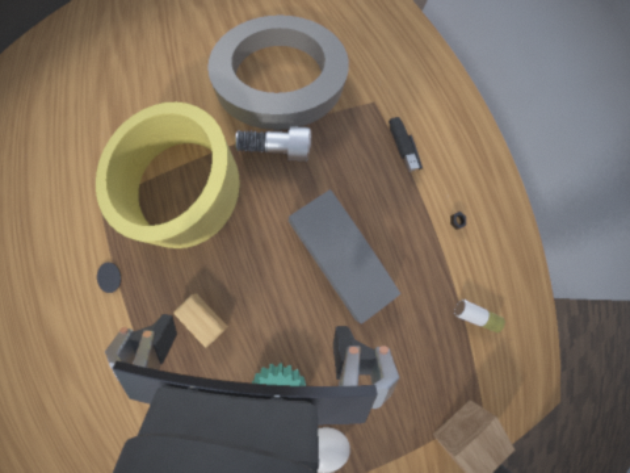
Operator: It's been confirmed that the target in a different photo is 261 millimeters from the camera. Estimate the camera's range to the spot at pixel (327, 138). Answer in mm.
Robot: Depth: 217 millimeters.
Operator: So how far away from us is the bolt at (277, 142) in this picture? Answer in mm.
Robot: Approximately 192 millimeters.
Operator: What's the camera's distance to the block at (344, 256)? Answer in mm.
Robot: 188 millimeters.
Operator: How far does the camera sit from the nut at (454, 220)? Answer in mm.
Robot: Somewhere near 213 millimeters.
